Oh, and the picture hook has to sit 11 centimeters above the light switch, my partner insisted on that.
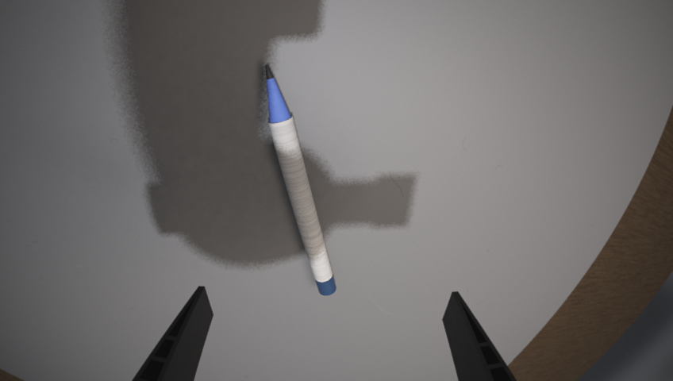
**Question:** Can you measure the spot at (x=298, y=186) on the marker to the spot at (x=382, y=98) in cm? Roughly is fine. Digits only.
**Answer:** 6

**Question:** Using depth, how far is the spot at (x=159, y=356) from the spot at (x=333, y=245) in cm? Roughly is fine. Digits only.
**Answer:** 13

